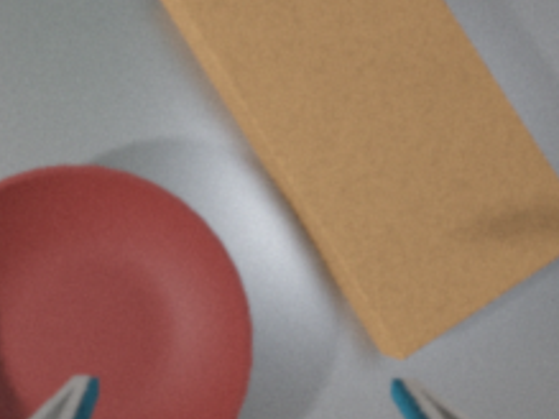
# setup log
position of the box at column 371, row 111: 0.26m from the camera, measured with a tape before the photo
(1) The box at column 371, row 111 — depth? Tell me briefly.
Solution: Seen from the camera, the box at column 371, row 111 lies at a depth of 0.26m.
